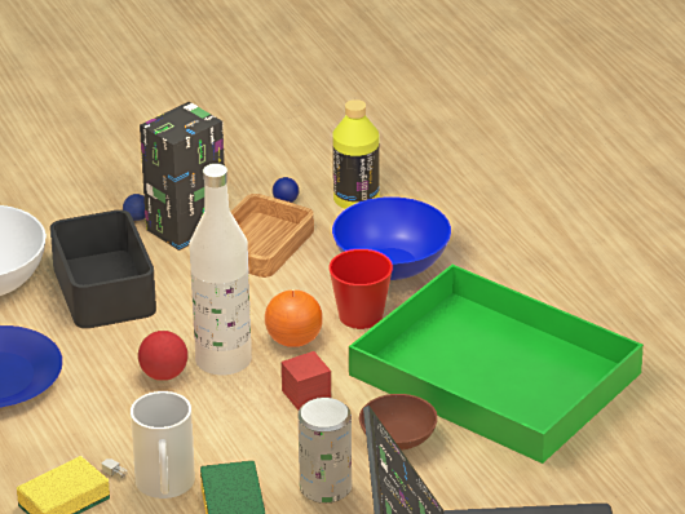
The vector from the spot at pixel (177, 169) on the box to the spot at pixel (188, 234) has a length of 0.12 m.
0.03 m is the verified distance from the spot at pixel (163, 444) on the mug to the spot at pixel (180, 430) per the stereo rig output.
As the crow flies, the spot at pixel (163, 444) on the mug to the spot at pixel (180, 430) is 0.03 m.
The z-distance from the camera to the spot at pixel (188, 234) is 3.71 m.
